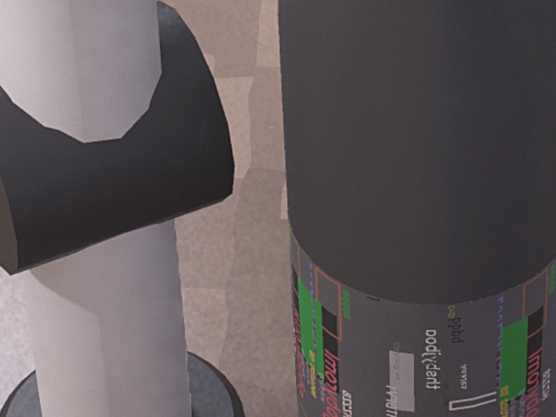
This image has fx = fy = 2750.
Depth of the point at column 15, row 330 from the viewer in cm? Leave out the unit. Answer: 101.9
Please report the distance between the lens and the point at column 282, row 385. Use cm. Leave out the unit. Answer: 99.3
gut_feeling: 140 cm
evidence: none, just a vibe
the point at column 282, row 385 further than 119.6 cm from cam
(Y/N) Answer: N
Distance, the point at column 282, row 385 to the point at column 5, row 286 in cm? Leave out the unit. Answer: 11.8
